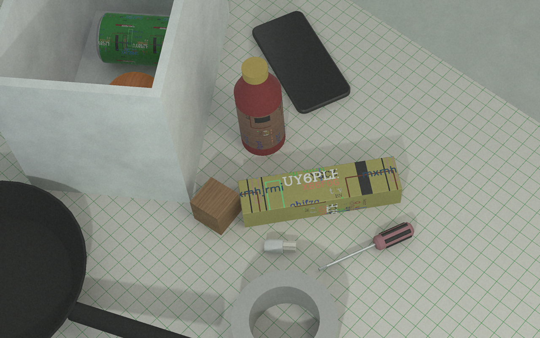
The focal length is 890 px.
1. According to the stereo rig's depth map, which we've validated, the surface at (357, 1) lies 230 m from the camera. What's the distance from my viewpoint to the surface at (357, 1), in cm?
230 m can't be right. It looks like about 226.8 cm.
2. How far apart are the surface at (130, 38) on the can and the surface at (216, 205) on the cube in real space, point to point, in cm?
26.4 cm
